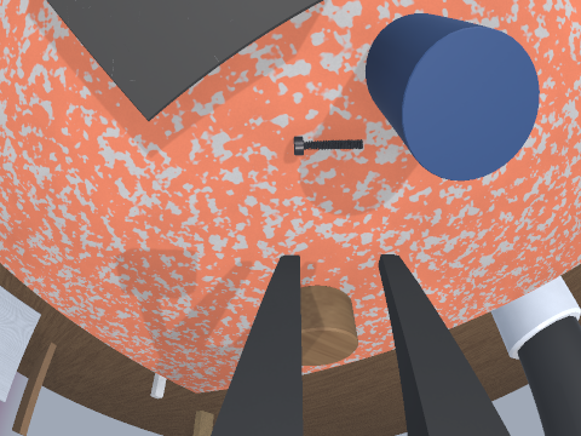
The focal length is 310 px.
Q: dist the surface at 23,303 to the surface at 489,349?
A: about 3.103 meters
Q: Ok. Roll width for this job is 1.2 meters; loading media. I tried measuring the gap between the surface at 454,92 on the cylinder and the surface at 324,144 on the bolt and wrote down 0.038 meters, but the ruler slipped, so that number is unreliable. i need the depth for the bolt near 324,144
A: about 0.118 meters
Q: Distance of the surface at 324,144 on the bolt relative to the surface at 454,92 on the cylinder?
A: about 0.058 meters
